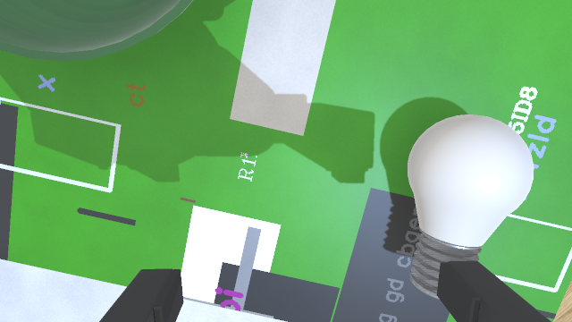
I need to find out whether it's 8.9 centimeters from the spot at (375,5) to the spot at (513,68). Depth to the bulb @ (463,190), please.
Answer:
12.2 centimeters.
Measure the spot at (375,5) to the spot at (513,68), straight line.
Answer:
7.1 centimeters.
